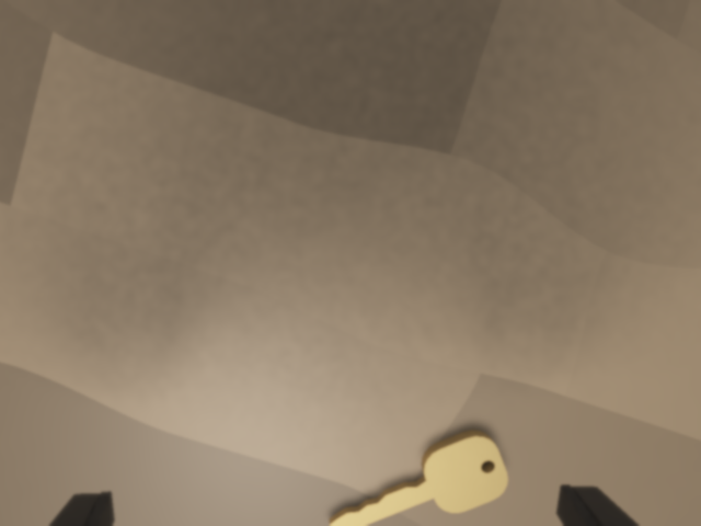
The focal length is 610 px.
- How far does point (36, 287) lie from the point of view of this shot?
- 0.146m.
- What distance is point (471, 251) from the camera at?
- 0.157m.
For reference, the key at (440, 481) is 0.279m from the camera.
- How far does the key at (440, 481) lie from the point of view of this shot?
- 0.279m.
